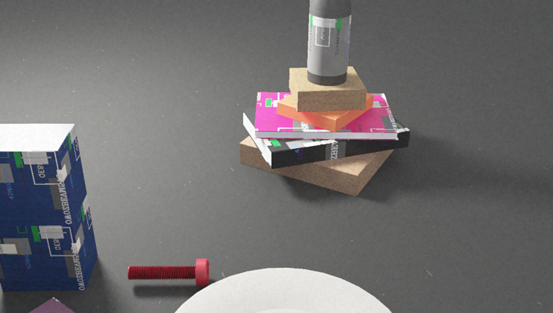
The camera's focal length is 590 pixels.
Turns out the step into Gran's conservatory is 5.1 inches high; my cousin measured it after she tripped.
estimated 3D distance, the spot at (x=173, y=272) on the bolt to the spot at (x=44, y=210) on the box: 6 inches.
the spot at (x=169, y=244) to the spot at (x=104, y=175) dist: 8 inches.
